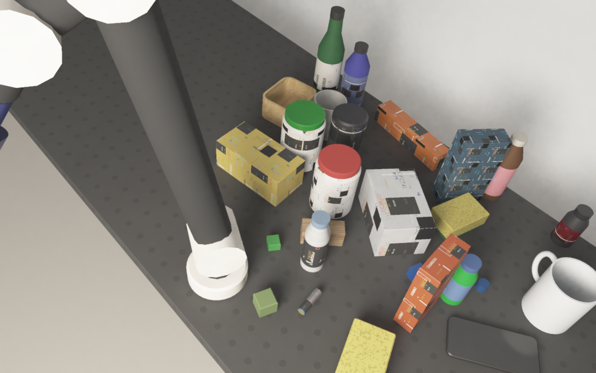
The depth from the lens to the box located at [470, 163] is 0.929 metres.
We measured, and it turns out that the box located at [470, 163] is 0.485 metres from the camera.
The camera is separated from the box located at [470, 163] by 0.485 metres.
